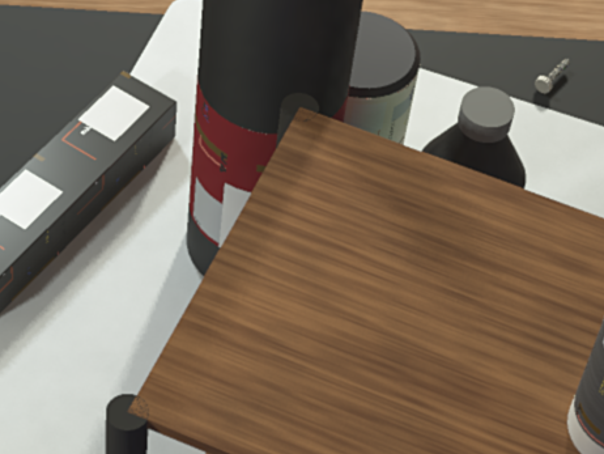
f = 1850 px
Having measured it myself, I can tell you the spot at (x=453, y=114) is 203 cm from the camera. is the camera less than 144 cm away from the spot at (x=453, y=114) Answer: No
